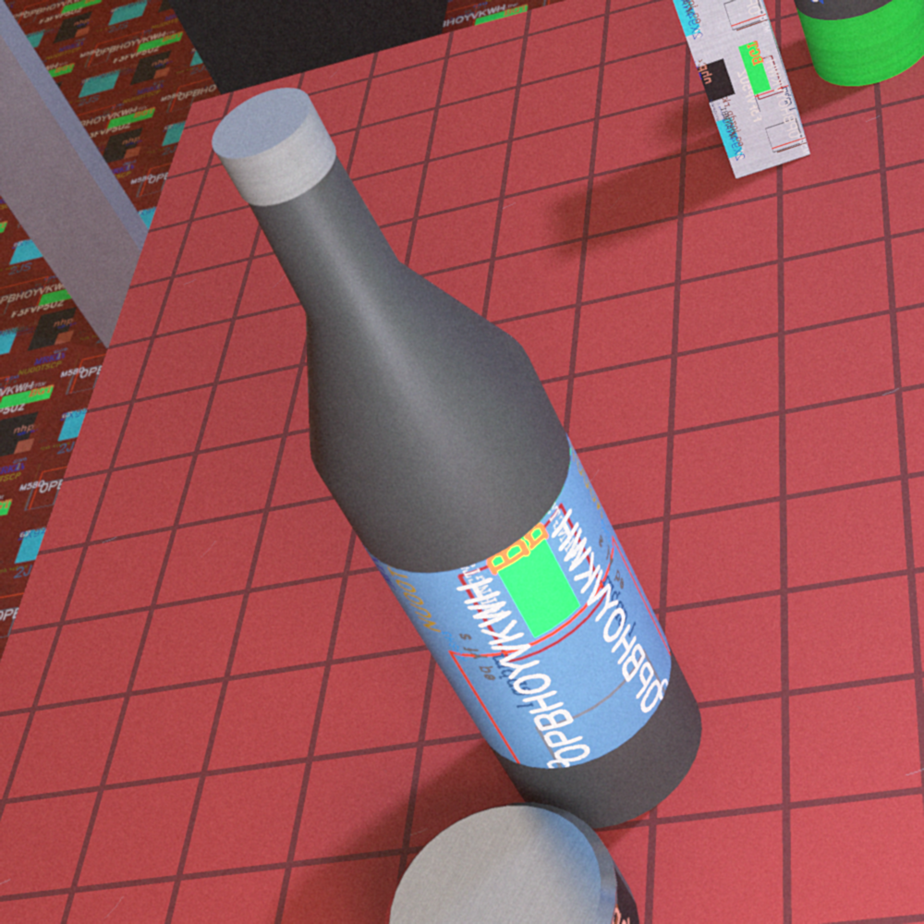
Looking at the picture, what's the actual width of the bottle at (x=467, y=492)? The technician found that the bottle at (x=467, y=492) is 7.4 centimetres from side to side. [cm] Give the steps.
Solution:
True span = 7.4 cm (from the question)
No estimate is needed, so the answer is 7.4 cm.
